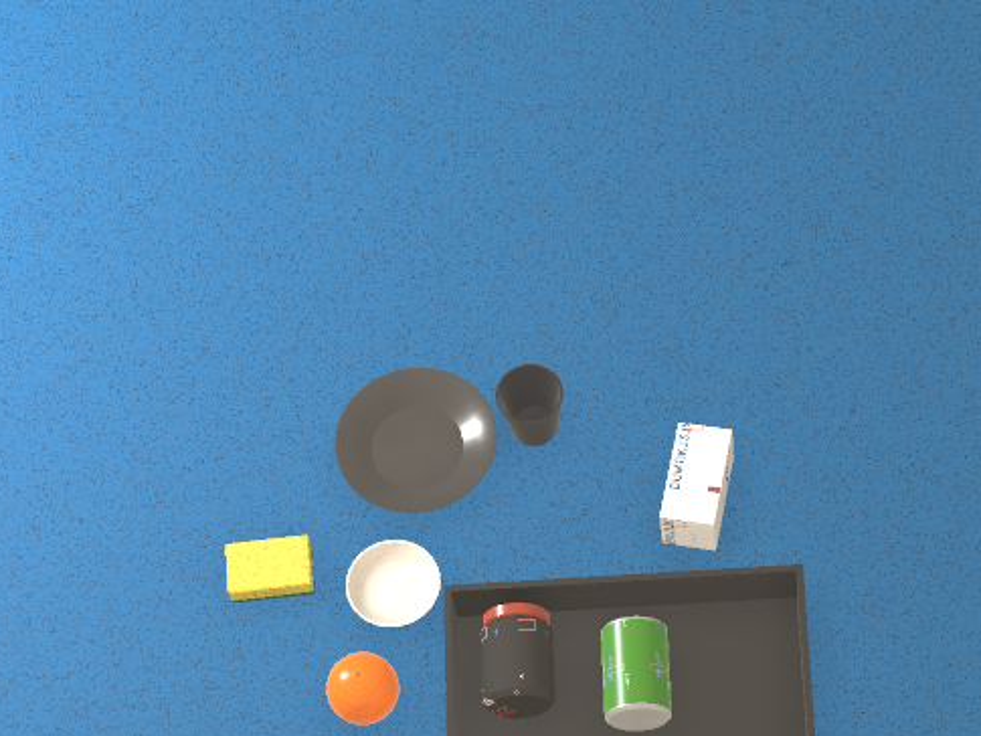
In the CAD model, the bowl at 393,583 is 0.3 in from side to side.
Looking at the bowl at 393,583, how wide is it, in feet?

I think there's been a mix-up: it looks like 0.3 ft, not 0.3 in.

